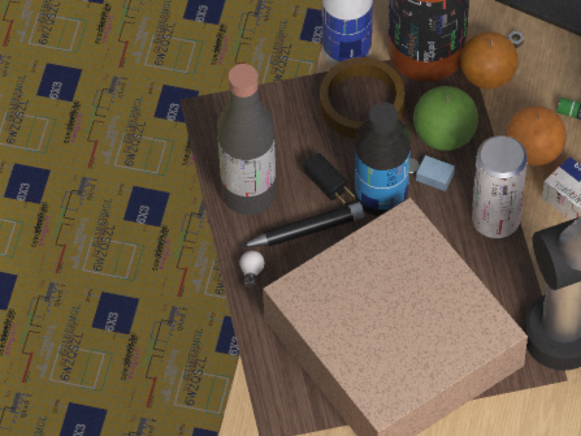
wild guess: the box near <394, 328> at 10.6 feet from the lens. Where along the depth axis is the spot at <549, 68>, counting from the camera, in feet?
10.4
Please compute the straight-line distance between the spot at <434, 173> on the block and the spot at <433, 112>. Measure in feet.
0.2
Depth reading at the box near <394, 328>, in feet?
9.6
